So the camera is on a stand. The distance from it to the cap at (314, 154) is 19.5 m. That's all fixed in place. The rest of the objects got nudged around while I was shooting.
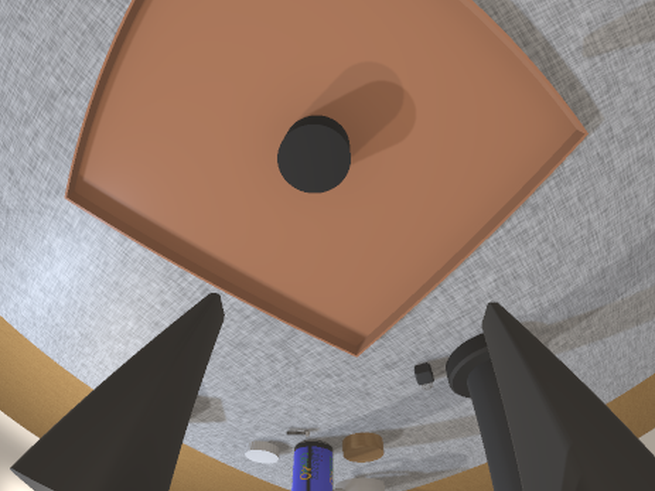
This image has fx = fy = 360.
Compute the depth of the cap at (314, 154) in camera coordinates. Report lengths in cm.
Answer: It looks closer to 19.5 centimetres, so I'd double-check that 19.5 m.
